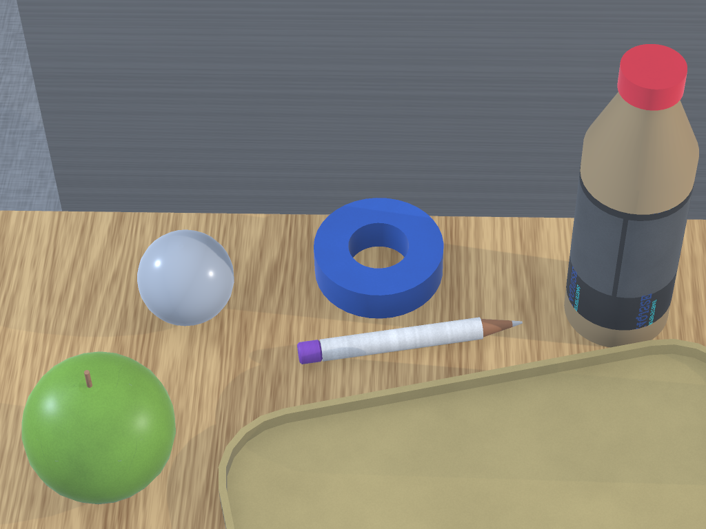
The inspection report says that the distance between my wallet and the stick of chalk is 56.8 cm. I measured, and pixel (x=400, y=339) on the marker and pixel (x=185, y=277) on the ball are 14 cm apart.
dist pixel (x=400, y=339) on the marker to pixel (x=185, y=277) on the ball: 14 cm
